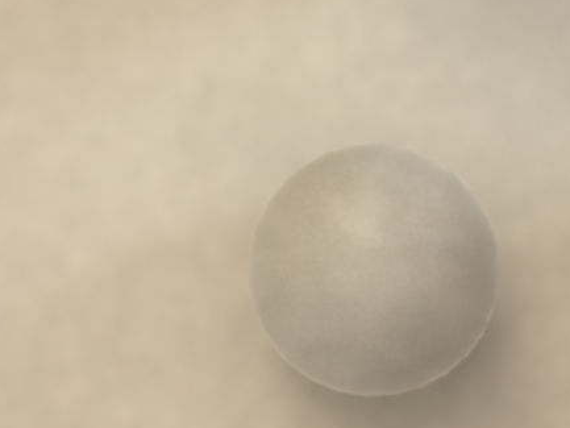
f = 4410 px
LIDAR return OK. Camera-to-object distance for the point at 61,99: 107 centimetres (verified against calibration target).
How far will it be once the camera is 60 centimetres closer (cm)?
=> 47 centimetres
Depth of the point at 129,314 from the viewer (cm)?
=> 105.7 centimetres
